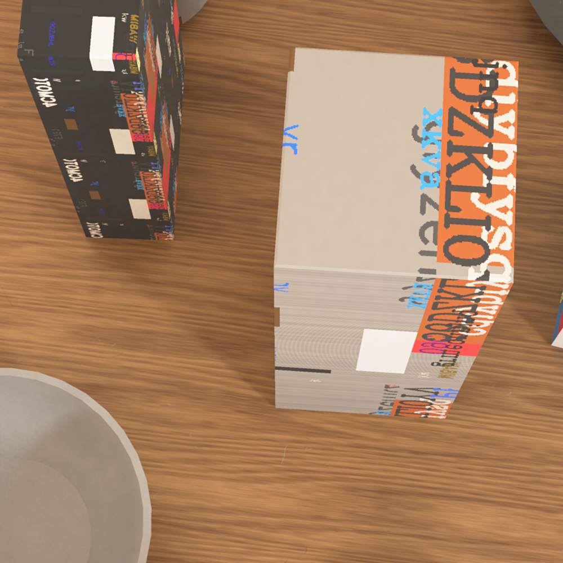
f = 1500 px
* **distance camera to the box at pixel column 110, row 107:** 508 mm
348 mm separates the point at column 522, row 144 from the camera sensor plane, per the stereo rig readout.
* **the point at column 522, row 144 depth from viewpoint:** 348 mm
